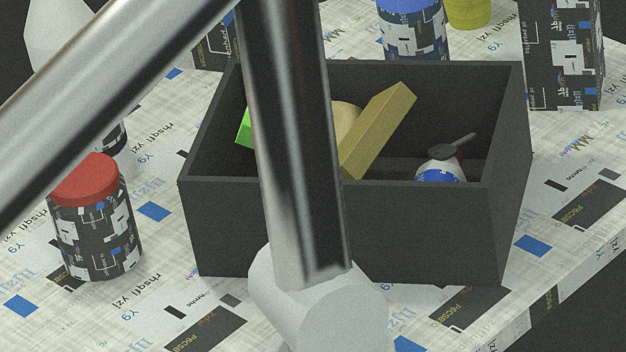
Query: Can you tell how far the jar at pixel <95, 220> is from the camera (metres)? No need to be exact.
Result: 2.2 metres
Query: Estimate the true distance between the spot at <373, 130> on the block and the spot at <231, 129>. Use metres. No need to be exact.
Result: 0.2 metres
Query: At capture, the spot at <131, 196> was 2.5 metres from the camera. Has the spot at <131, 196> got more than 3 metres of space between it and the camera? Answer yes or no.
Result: no
